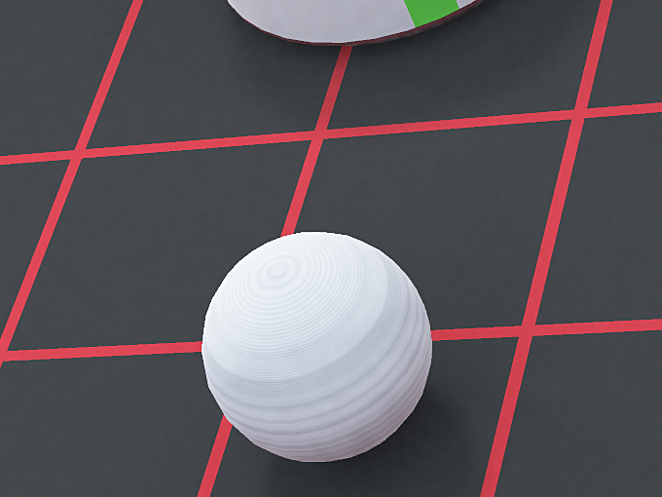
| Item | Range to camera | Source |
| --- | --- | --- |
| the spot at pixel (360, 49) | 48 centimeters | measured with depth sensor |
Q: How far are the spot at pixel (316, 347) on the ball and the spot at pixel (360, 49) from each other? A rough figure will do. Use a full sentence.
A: From the spot at pixel (316, 347) on the ball to the spot at pixel (360, 49) it is 10 centimeters.
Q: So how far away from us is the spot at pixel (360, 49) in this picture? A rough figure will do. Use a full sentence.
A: Seen from the camera, the spot at pixel (360, 49) lies at a depth of 48 centimeters.
